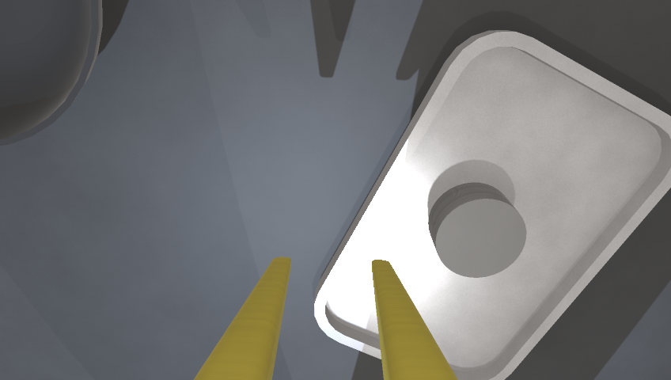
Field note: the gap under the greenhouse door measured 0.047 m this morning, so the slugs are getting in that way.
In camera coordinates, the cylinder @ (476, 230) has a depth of 0.25 m.
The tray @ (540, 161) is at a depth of 0.258 m.
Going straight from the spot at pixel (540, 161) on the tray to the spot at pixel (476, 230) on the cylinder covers 0.057 m.
